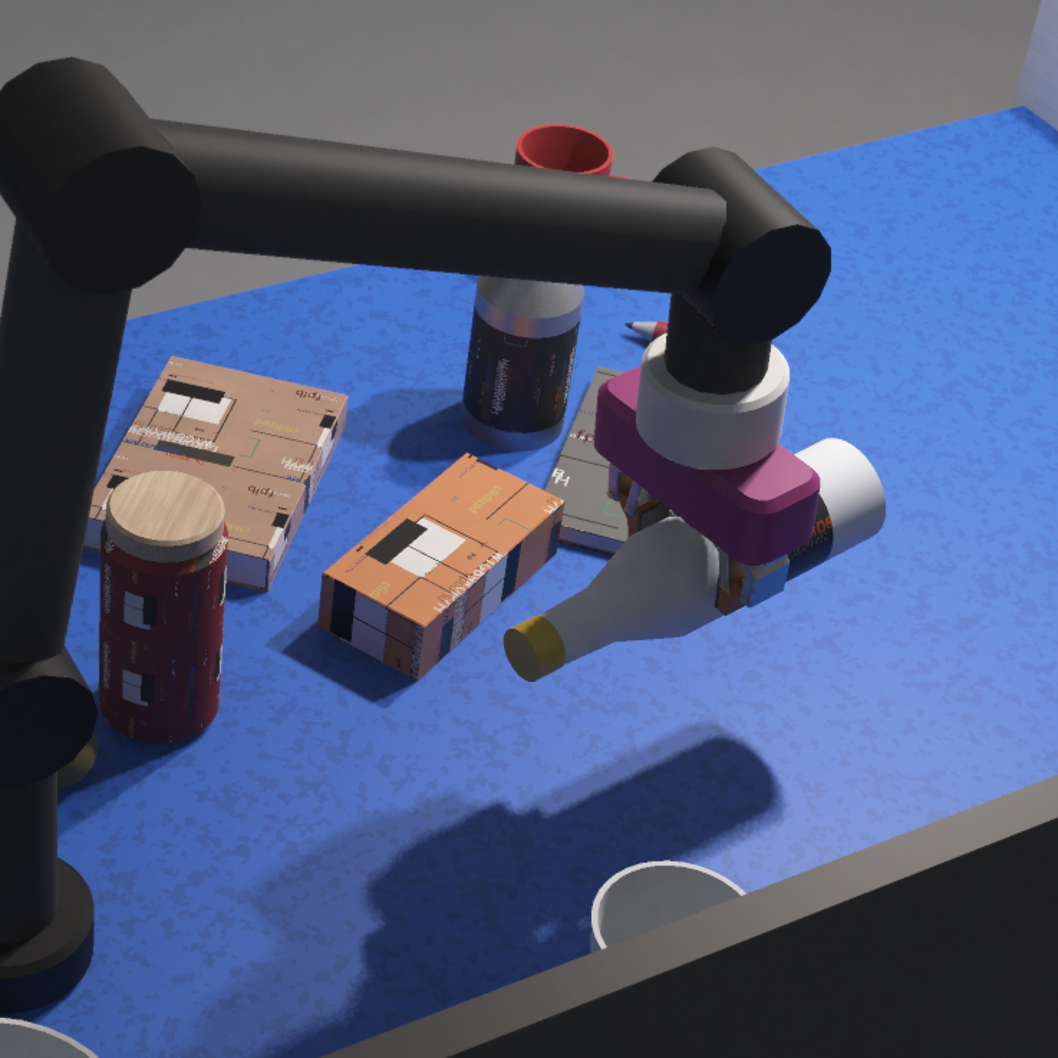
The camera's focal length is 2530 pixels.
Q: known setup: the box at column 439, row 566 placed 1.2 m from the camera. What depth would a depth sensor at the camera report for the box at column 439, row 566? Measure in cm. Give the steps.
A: Distance ≈ 120.0 cm (from the question)
So the depth is 120.0 cm.
